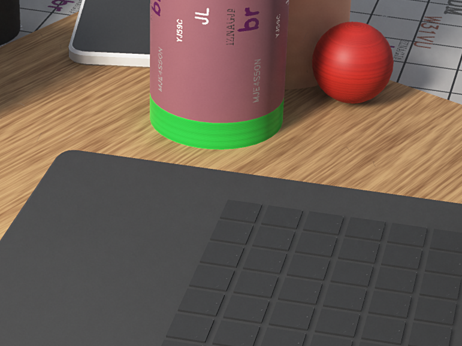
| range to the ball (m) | 0.818 |
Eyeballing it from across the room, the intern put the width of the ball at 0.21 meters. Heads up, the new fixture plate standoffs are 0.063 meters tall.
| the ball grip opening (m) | 0.042 |
